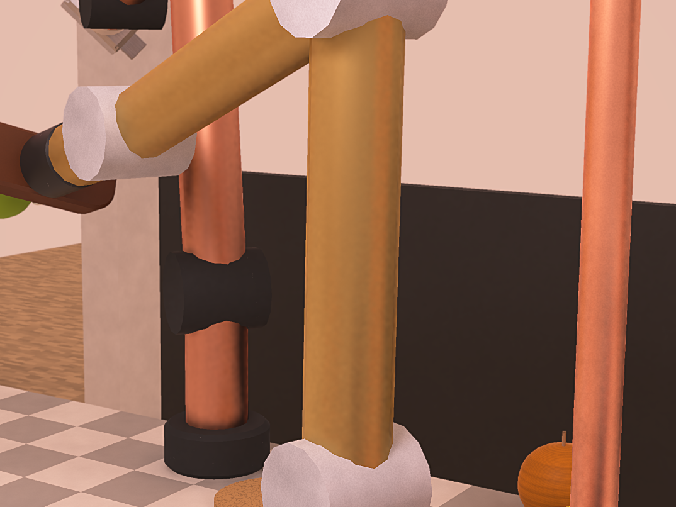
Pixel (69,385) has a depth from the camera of 3947 millimeters.
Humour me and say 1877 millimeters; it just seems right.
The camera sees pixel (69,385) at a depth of 3947 millimeters.
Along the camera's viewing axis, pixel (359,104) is 613 millimeters out.
